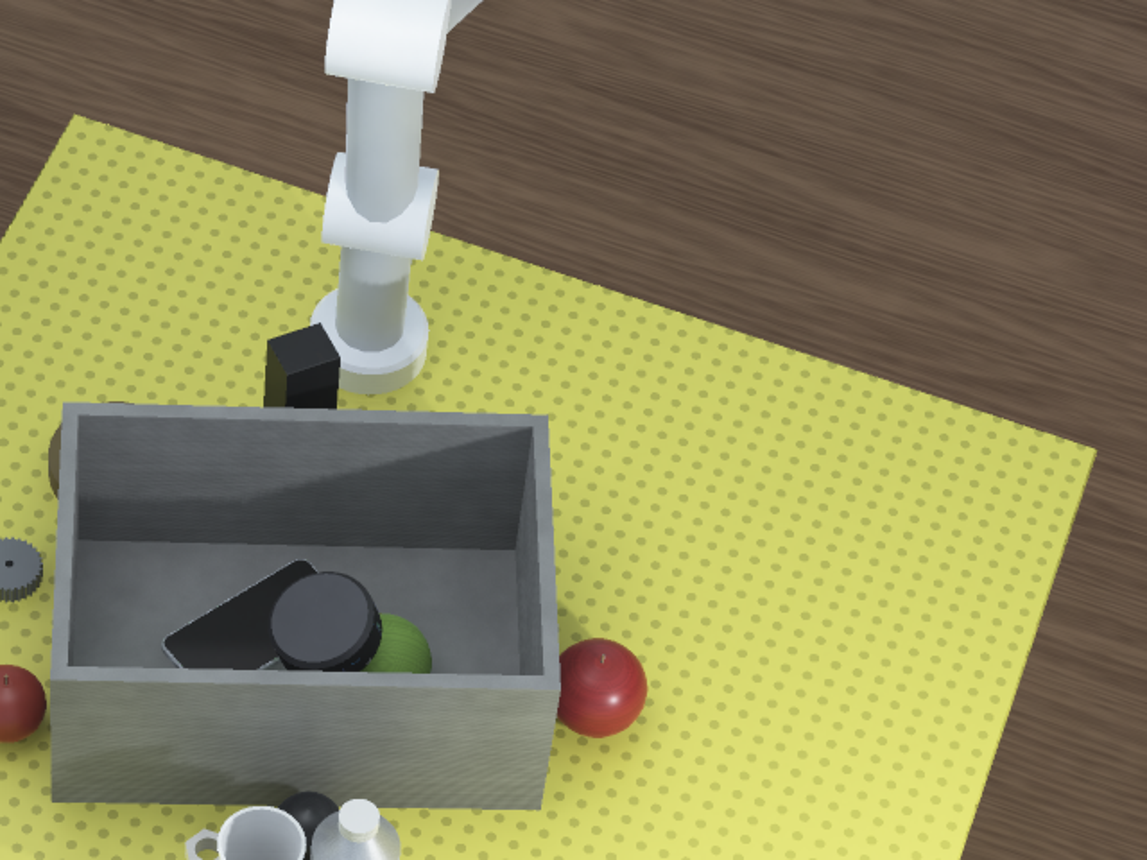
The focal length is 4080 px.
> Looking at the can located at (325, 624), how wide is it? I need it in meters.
0.09 m
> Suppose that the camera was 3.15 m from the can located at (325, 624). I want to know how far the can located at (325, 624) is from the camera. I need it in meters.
3.15 m
